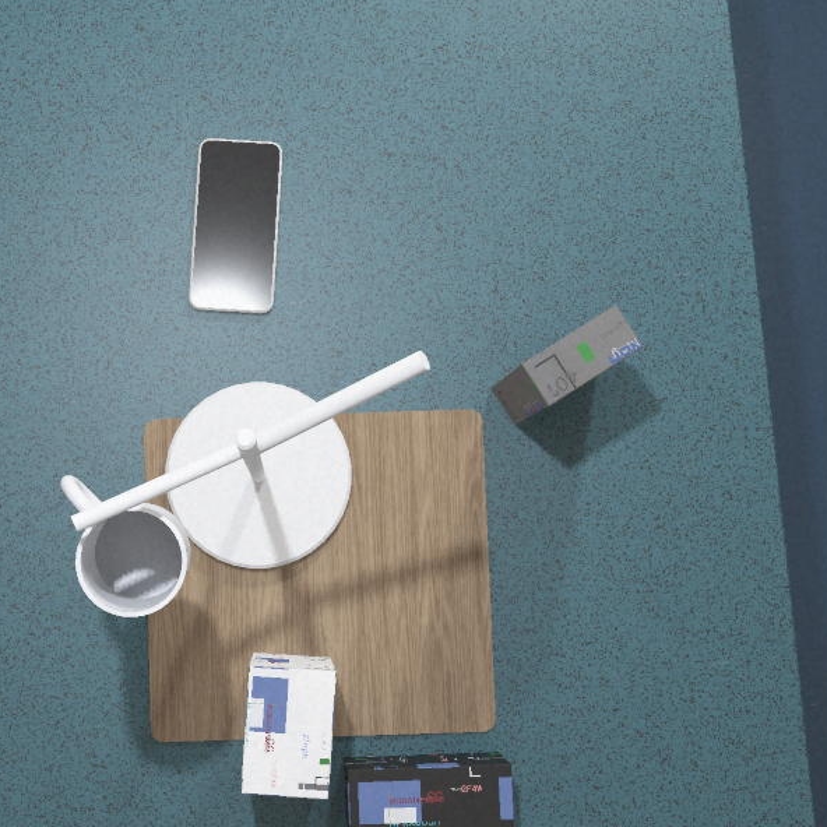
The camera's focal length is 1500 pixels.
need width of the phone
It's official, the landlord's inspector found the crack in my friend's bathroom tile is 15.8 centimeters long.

7.2 centimeters

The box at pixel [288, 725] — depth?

112.7 centimeters

